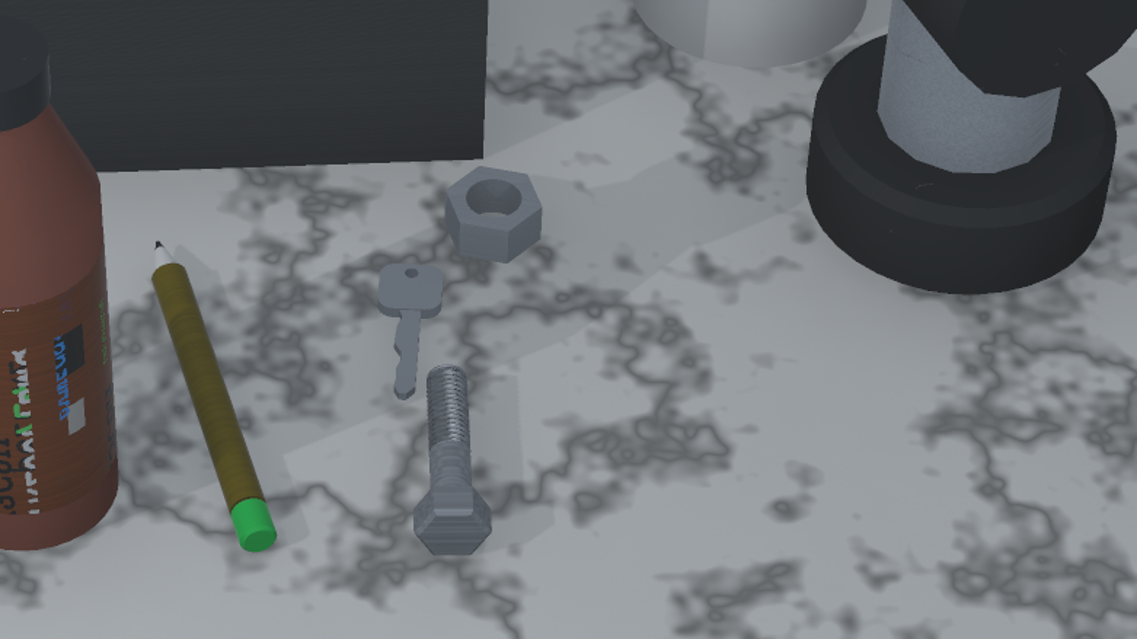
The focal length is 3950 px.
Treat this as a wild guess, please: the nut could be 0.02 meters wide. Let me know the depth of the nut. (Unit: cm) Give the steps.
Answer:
Physical span ≈ 2.8 cm
Edges: (446, 212), (541, 217)
Span in the image = √((541 − 446)² + (217 − 212)²) = 95 px
Depth = focal length × physical span ÷ span in the image = 3950 × 2.8 ÷ 95 = 116.4 cm
